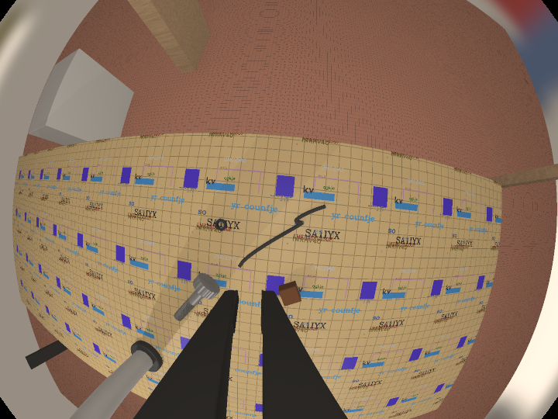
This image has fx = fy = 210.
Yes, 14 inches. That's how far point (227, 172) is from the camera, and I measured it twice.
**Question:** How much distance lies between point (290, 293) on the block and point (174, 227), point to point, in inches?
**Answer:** 9.4 inches

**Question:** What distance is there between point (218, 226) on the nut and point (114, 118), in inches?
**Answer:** 64.6 inches

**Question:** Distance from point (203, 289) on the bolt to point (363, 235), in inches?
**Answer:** 11.2 inches

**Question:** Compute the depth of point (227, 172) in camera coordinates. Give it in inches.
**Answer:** 14 inches

